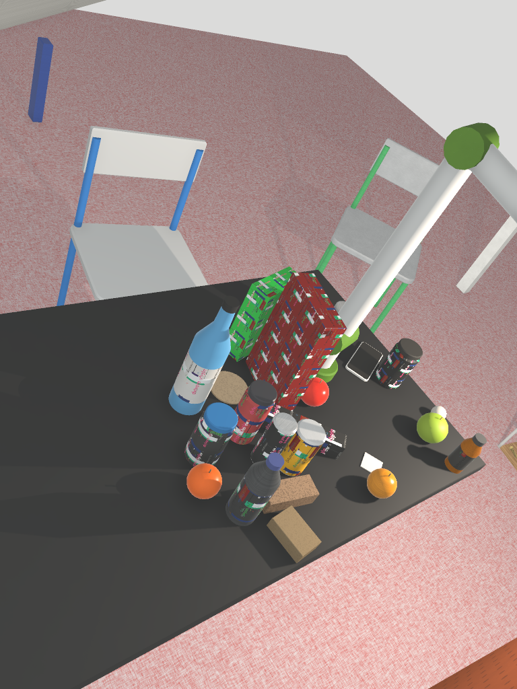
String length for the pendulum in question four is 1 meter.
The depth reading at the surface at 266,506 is 1.195 meters.
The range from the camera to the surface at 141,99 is 4.161 meters.
